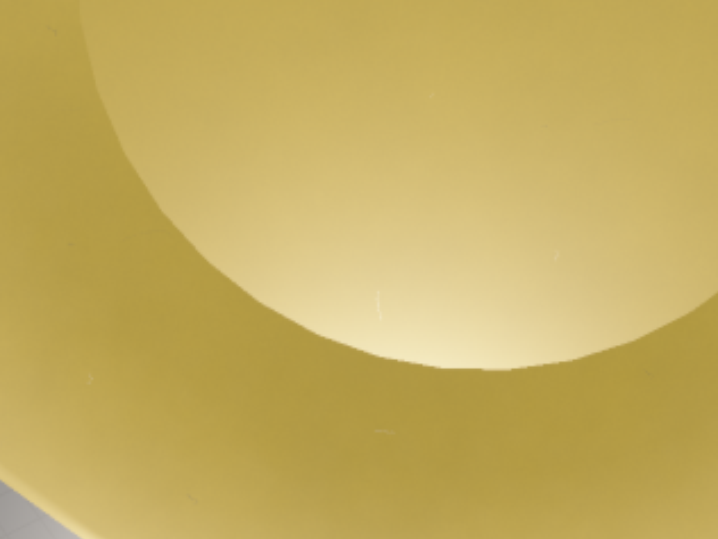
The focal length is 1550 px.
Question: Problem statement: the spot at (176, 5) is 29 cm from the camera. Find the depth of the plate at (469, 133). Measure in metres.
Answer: about 0.293 m

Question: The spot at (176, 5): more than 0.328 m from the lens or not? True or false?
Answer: false

